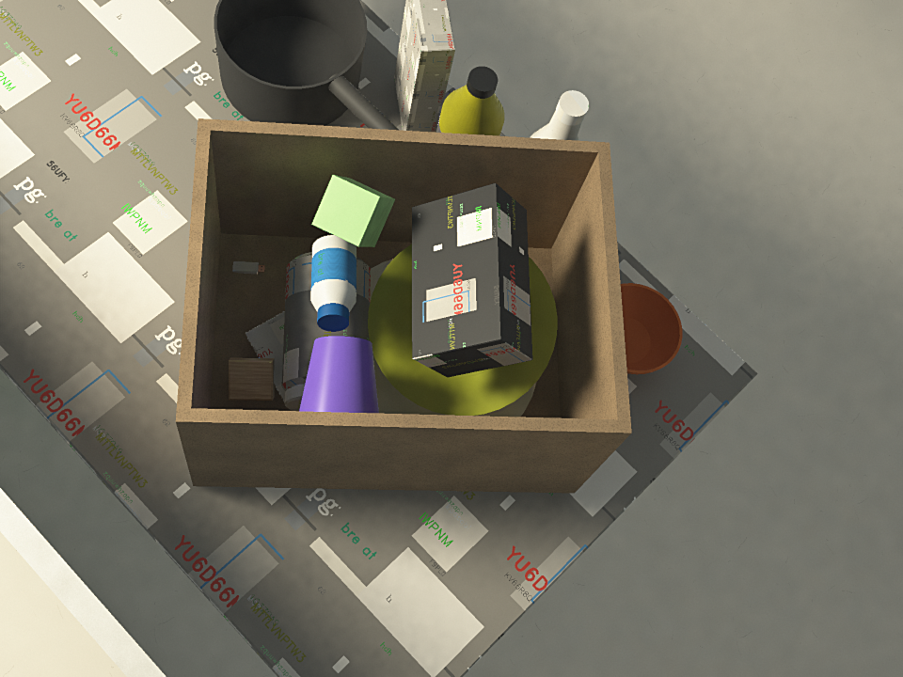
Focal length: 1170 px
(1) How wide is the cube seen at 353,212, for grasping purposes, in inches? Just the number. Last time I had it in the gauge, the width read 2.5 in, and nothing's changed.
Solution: 2.5
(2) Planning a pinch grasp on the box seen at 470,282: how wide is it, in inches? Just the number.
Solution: 4.3
